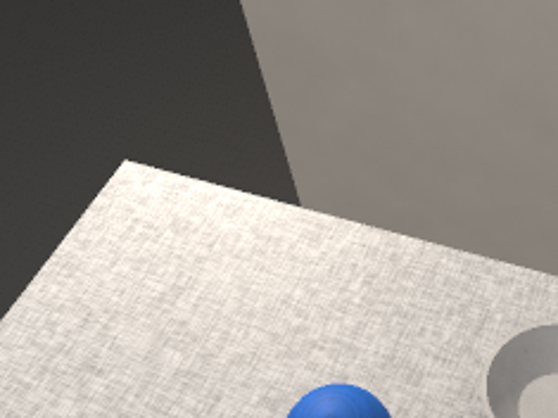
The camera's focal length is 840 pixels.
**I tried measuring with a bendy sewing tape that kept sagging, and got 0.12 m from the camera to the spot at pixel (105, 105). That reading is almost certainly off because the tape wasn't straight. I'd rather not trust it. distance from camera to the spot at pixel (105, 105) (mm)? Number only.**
1824

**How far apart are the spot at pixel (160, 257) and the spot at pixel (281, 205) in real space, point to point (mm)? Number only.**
99

